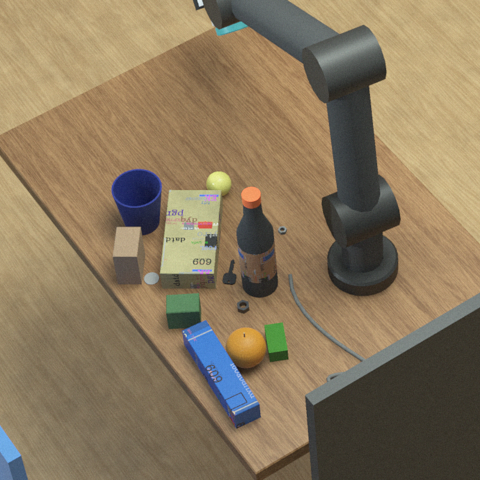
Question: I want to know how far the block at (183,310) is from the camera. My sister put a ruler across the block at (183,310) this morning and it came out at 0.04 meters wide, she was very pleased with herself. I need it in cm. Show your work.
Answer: Actual span ≈ 4.0 cm (from the question)
Edge pixels: (166, 312), (201, 310)
Span in pixels = √((201 − 166)² + (312 − 310)²) = 35 px
Focal length ≈ 2030 px
Distance = focal length × actual span / span in pixels = 2030 × 4.0 / 35 = 232.0 cm
